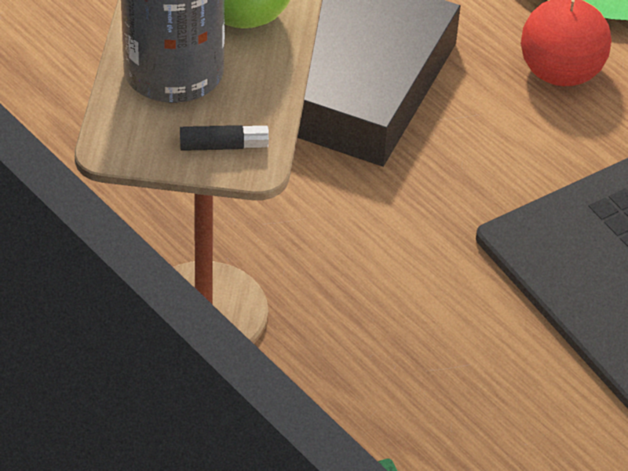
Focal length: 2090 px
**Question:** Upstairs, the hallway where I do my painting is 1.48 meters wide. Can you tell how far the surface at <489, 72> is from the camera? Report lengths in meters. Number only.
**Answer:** 1.66

